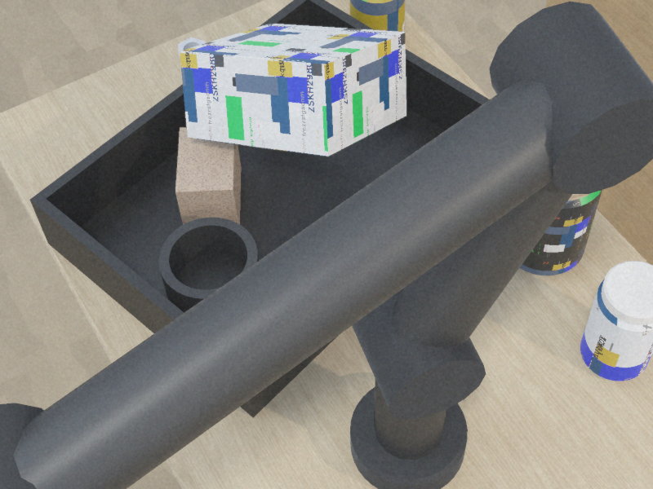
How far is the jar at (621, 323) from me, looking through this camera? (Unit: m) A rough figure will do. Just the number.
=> 0.92
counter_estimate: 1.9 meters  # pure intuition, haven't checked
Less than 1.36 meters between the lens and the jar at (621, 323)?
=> Yep.
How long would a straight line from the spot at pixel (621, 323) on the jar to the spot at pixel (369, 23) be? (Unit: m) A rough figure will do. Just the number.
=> 0.48
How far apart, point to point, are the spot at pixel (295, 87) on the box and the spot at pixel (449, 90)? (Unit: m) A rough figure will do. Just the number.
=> 0.22
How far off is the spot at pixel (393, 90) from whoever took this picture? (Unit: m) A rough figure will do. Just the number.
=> 1.07
